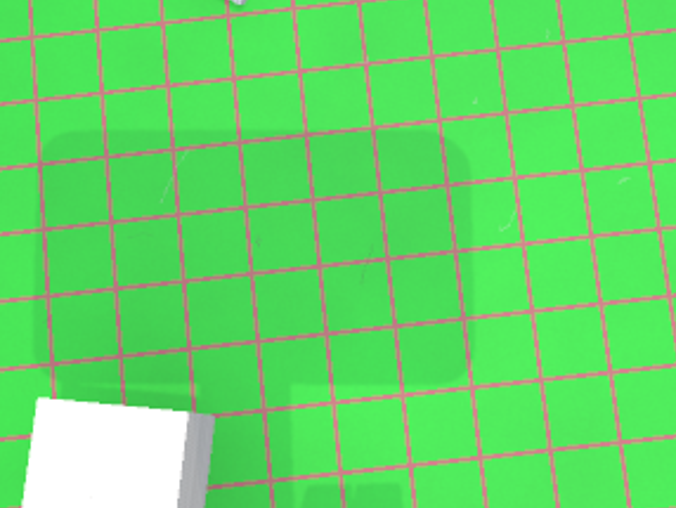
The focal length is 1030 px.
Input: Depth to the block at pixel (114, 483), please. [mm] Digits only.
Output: 182
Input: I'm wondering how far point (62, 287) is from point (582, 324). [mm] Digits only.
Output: 107
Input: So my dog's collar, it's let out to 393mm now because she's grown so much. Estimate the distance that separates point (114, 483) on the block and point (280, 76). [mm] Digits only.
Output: 91
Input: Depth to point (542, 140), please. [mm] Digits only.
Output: 216
